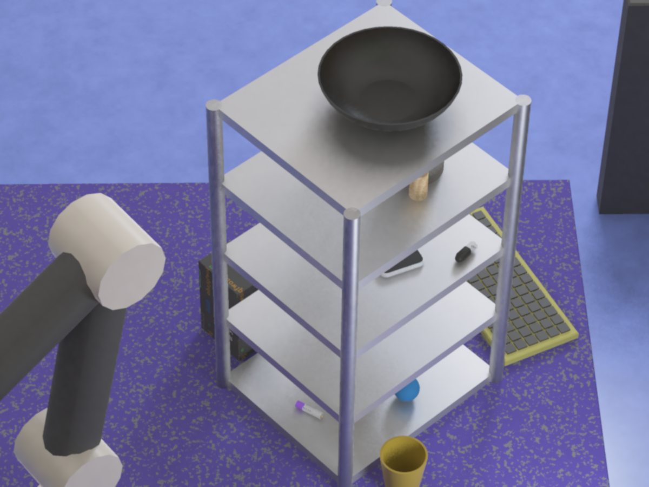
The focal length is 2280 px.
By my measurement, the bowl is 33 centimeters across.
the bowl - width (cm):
33
